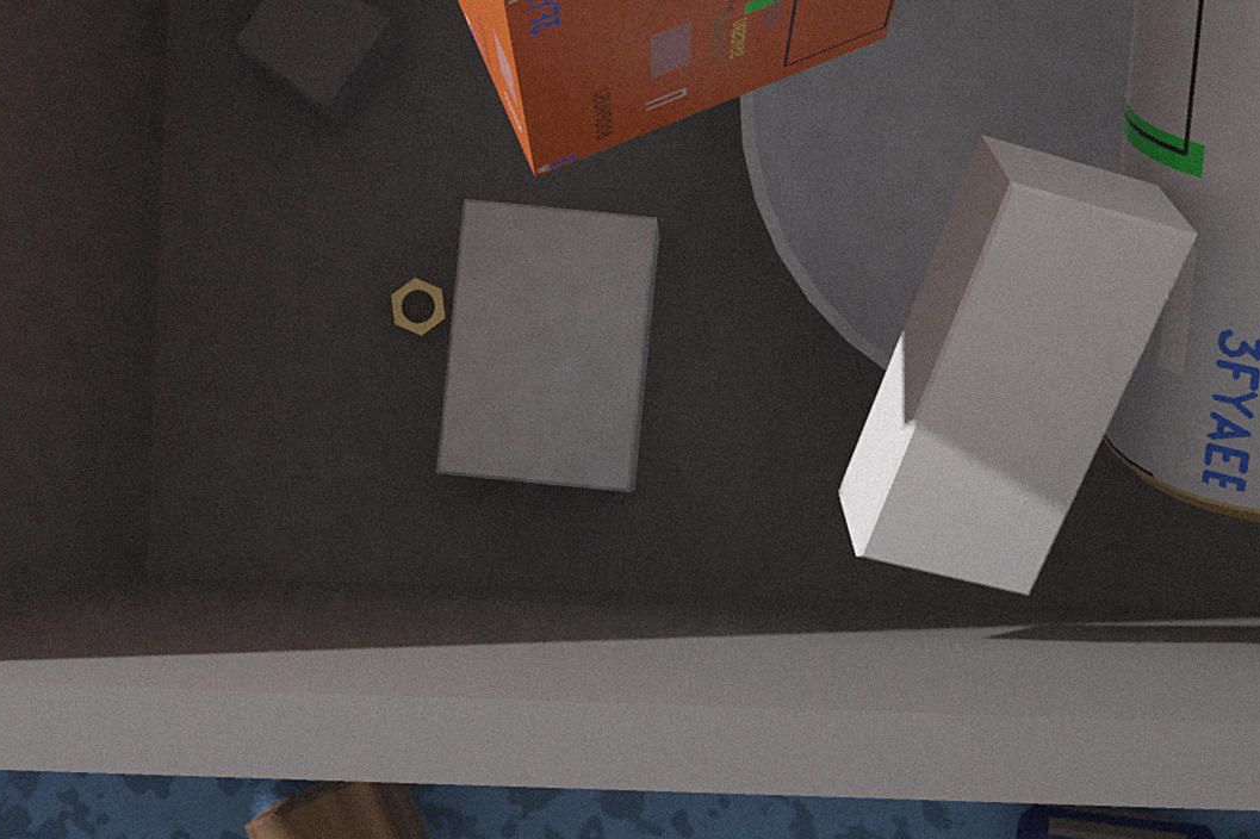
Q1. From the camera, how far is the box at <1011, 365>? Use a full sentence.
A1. The depth of the box at <1011, 365> is 33.4 centimetres.

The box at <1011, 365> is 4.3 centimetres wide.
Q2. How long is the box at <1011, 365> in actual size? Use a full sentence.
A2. Along its longest axis, the box at <1011, 365> measures 8.3 centimetres.

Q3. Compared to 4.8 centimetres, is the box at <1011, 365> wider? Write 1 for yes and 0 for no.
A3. 0

